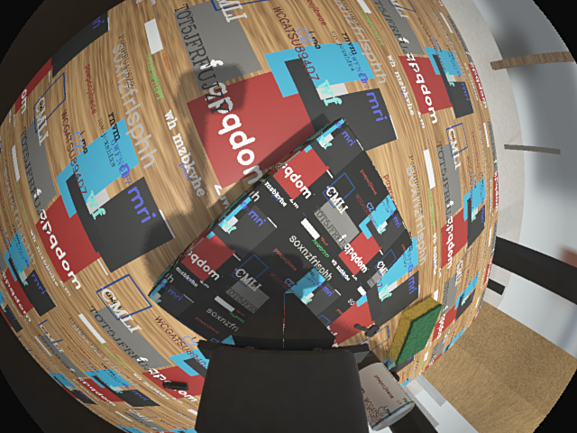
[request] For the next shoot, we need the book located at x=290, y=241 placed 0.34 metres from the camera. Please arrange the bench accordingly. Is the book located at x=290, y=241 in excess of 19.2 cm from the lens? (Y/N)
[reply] N
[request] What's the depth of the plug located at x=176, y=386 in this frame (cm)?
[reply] 17.6
